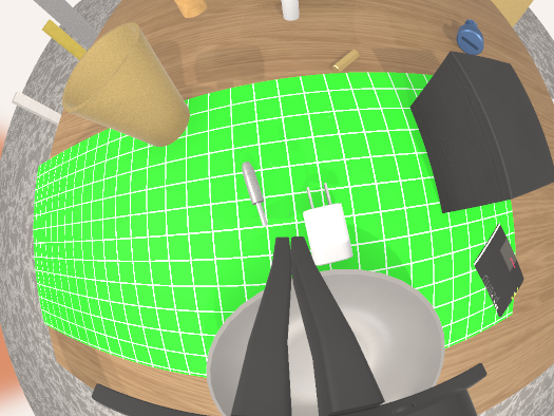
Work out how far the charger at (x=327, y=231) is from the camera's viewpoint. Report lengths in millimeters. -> 144
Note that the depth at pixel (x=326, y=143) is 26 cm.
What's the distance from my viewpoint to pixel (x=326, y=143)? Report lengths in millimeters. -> 260
